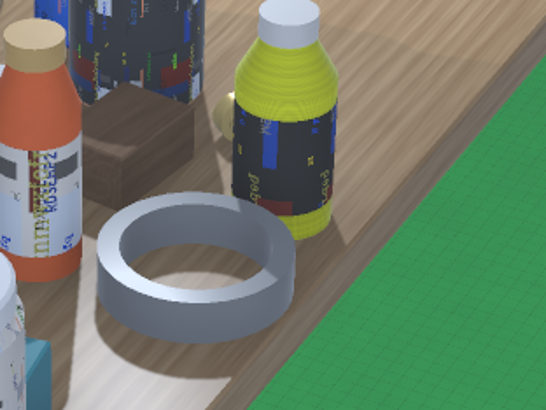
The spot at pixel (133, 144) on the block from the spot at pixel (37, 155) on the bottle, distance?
0.1 m

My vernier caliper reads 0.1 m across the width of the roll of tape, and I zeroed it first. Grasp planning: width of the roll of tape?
0.1 m

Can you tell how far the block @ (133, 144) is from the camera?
1.56 m

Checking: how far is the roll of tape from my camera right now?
1.46 m

